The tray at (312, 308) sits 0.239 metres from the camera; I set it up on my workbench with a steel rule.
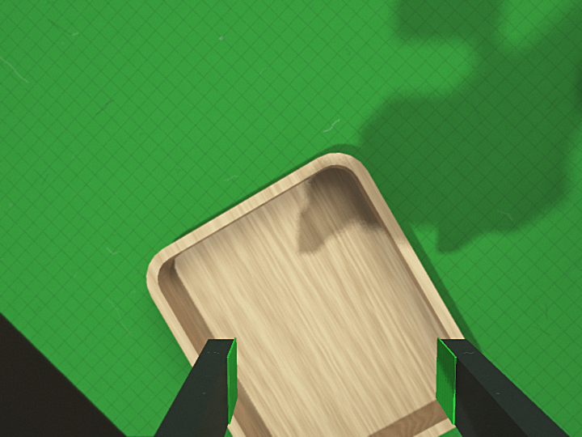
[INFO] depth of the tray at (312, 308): 0.239 metres.
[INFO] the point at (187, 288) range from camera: 0.242 metres.
